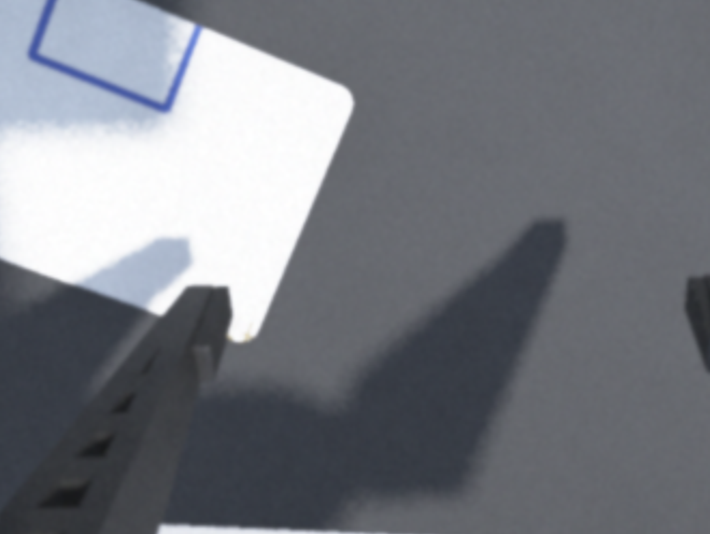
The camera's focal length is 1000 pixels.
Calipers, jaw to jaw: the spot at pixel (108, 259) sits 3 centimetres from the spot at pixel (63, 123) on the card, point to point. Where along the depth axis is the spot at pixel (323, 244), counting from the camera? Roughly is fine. 22 centimetres.
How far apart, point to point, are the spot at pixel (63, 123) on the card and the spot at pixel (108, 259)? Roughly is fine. 3 centimetres.
